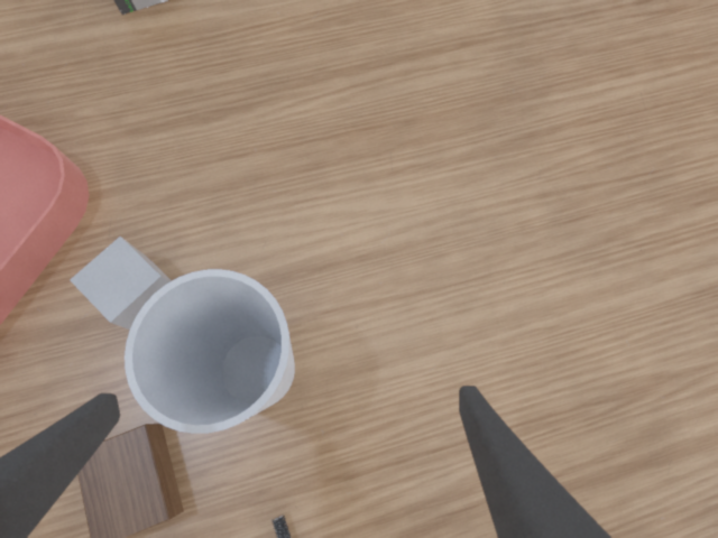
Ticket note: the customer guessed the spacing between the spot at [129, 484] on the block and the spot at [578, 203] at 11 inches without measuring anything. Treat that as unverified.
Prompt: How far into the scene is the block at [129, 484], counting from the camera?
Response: Around 9.4 inches.

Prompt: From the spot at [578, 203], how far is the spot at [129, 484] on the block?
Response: Around 12.8 inches.

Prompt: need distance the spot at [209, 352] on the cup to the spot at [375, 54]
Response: Around 10 inches.

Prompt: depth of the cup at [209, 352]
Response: Around 10 inches.

